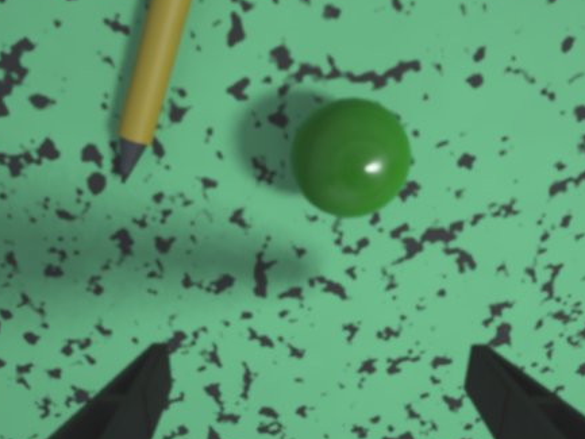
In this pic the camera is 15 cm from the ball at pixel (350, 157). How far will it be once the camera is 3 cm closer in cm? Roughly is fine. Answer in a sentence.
Going by the figure you gave, it's 12 cm.

